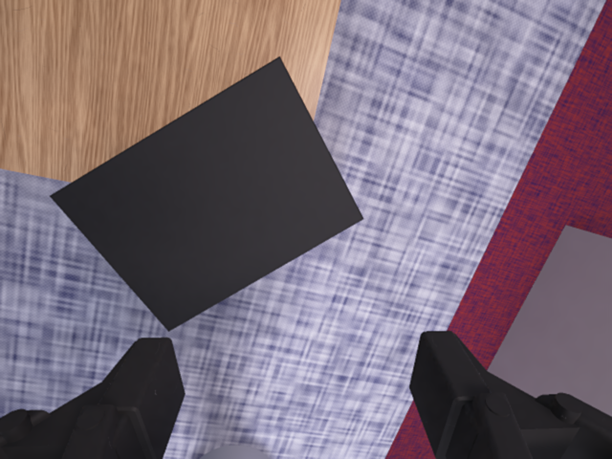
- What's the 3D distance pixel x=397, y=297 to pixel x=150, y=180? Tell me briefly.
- Looks like 23.9 cm.
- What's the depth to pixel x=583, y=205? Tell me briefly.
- The camera is 116.6 cm from pixel x=583, y=205.
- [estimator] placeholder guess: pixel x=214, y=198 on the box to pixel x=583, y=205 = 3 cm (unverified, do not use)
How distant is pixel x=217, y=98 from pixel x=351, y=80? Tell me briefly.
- Around 12 cm, point to point.
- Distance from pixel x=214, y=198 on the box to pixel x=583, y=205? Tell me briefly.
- About 148.6 cm.
